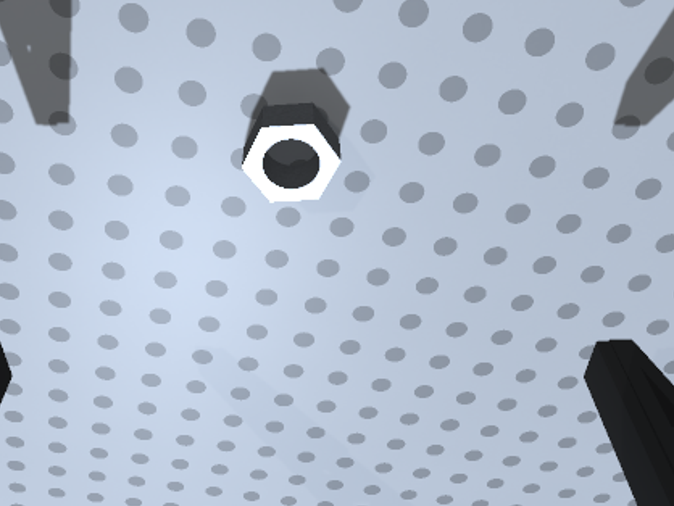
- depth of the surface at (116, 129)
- 13.6 centimetres
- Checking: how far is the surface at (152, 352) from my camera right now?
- 17.4 centimetres
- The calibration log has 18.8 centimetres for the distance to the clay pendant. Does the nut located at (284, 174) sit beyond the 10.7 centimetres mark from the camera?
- Yes
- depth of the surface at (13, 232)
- 15 centimetres
